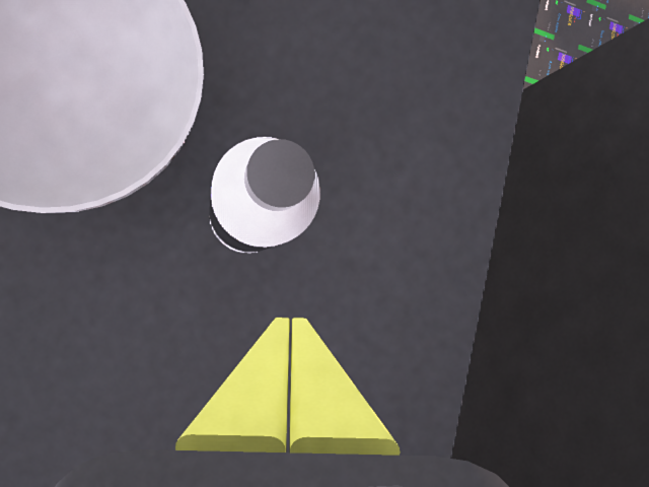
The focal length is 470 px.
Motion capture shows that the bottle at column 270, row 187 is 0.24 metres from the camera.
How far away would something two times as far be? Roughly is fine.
0.48 metres
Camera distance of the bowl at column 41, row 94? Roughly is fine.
0.37 metres
